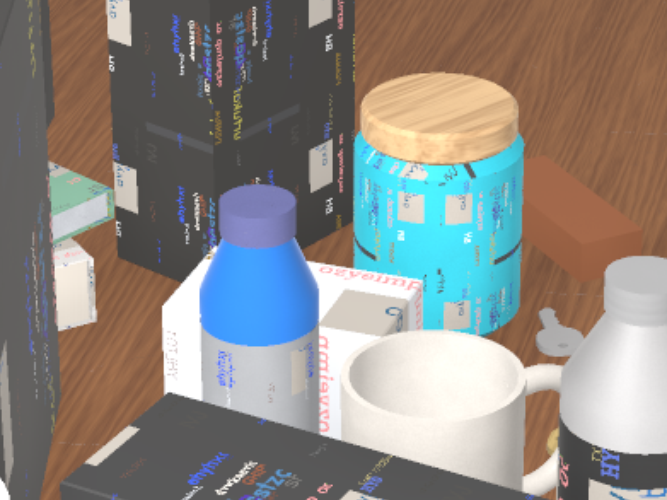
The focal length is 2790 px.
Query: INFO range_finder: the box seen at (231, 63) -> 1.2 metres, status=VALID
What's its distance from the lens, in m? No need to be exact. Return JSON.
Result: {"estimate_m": 1.2}
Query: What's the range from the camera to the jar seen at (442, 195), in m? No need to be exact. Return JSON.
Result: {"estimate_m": 1.16}
